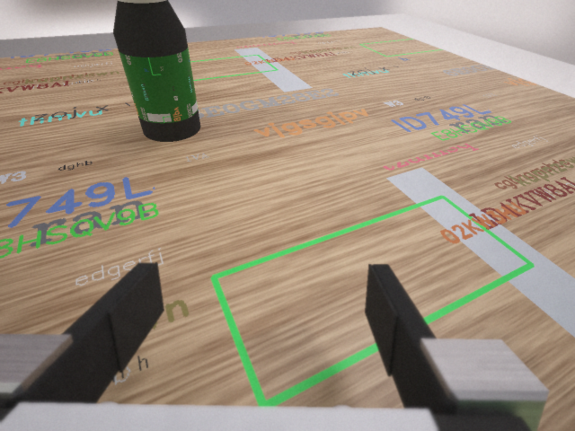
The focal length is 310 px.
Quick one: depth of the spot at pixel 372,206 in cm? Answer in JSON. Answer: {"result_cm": 18.8}
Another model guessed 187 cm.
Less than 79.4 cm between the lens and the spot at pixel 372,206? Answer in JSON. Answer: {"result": true}
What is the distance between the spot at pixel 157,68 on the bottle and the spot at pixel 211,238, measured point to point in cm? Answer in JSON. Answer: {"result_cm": 11.8}
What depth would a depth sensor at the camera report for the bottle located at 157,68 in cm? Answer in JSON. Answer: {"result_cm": 19.7}
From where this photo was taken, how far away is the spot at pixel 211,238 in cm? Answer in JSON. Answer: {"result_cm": 16.3}
